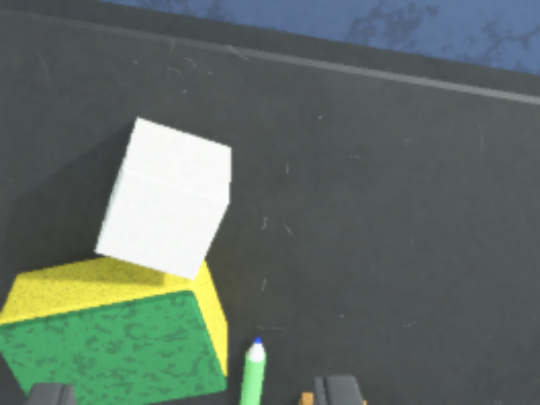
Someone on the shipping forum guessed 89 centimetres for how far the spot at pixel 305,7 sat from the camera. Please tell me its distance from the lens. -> Around 87 centimetres.
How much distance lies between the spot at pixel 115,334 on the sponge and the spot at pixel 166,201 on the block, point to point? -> Around 7 centimetres.
